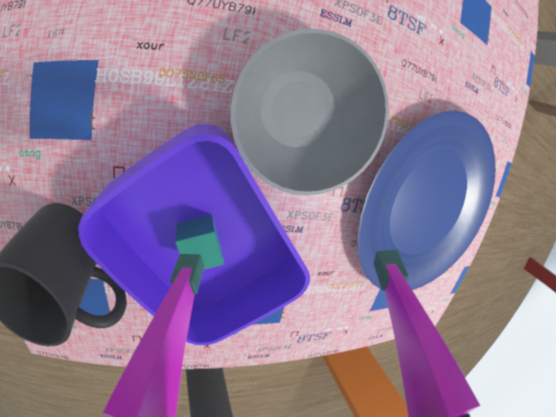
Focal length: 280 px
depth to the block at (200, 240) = 20.3 cm
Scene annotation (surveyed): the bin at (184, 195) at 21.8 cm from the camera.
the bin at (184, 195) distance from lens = 21.8 cm
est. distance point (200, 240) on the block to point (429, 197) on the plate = 26 cm
